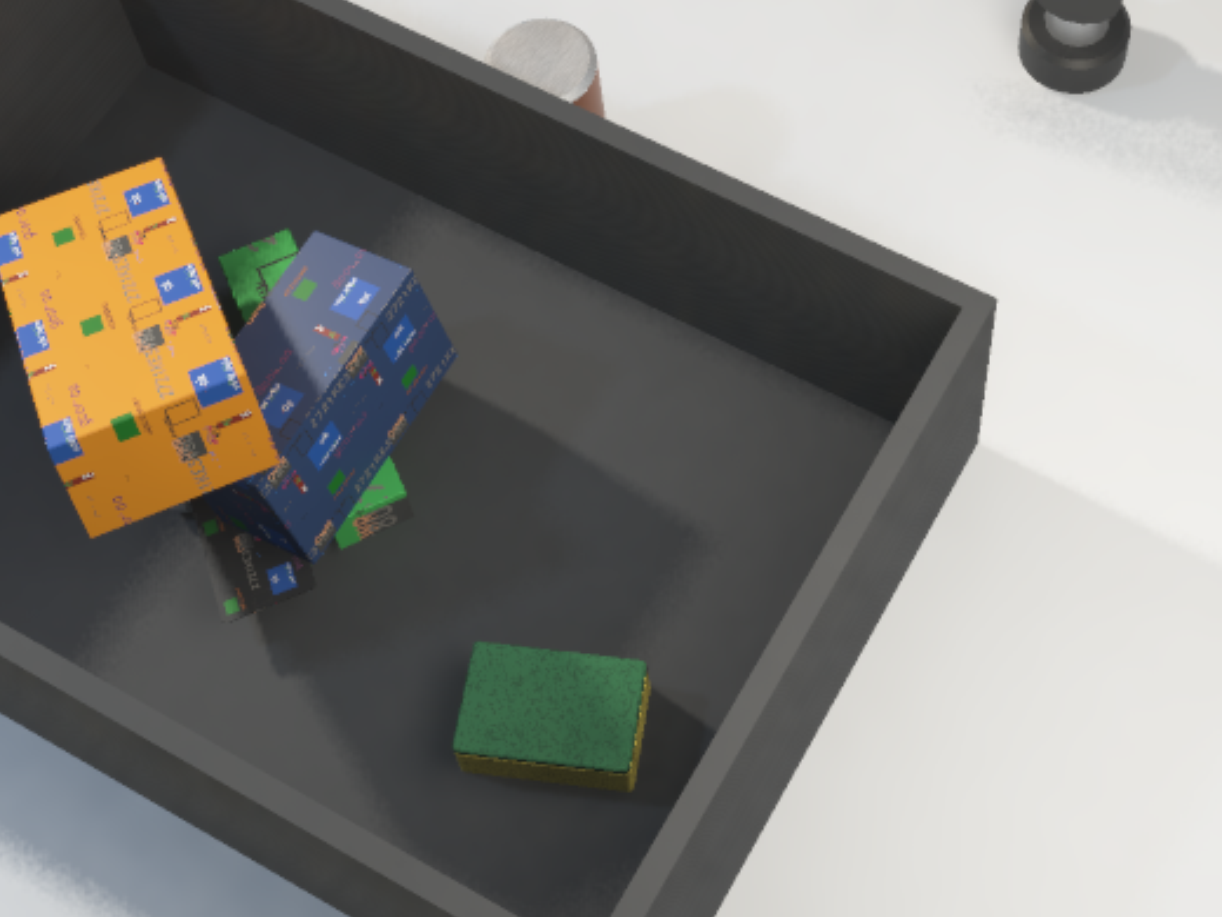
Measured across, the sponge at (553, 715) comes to 7 cm.
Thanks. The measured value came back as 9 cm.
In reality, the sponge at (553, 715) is 9 cm wide.
